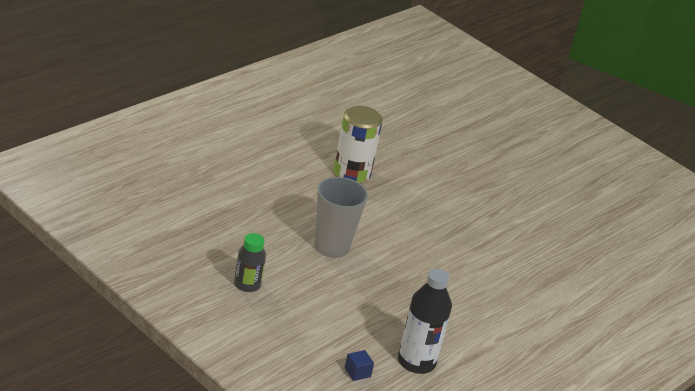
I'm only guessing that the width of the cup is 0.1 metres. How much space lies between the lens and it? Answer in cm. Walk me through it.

Physical size ≈ 6.9 cm
Edges: (316, 210), (358, 224)
Size in the image = sqrt((358 - 316)^2 + (224 - 210)^2) = 44 px
Focal length ≈ 1460 px
Distance from the camera = focal length * physical size / size in the image = 1460 * 6.9 / 44 = 229.0 cm
